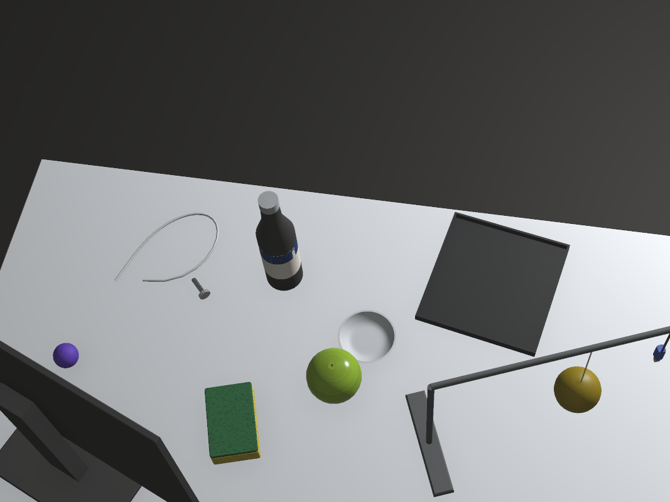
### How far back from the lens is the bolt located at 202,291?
1735 millimetres

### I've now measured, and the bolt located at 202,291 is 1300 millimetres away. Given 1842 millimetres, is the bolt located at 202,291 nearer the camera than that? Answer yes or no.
Yes

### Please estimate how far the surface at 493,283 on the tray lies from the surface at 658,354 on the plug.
233 millimetres

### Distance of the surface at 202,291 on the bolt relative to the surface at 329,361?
199 millimetres

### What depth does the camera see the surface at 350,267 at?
1319 millimetres

